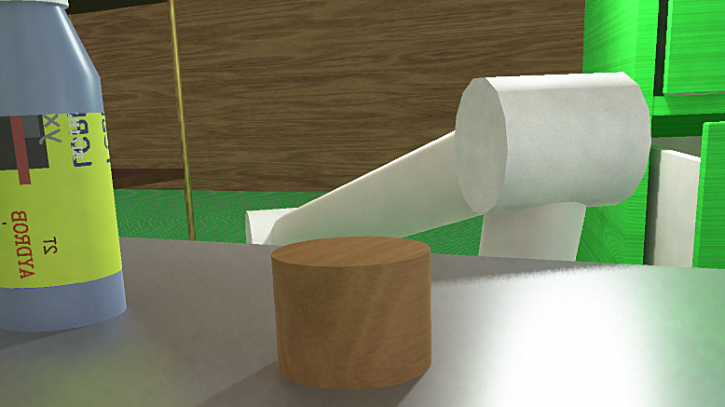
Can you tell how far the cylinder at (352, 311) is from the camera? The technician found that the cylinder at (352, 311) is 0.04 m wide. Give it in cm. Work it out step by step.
Physical span = 4.0 cm, as given
Opposite edges: (275, 314), (431, 311)
Span in pixels = √((431 - 275)² + (314 - 311)²) = 156 px
Focal length ≈ 750 px
Depth = focal length × physical span / span in pixels = 750 × 4.0 / 156 = 19.2 cm
